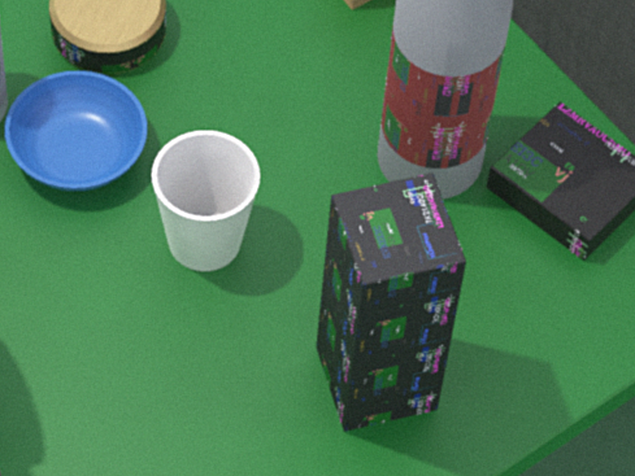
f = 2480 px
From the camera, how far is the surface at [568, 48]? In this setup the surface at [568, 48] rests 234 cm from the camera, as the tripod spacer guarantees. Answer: 234 cm
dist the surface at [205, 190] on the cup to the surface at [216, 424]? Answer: 17 cm
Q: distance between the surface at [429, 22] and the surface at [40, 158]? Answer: 32 cm
